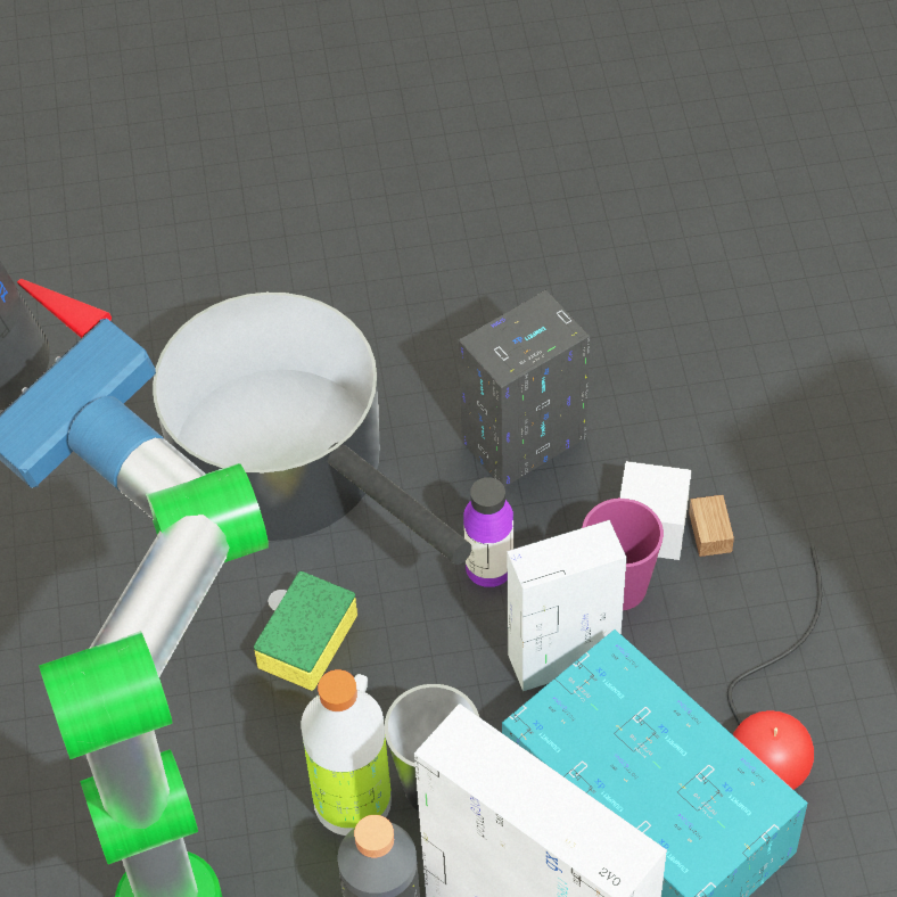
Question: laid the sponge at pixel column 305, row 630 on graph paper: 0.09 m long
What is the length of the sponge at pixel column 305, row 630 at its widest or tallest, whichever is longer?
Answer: 0.09 m

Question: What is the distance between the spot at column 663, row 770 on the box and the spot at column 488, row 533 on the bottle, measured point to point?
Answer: 0.26 m

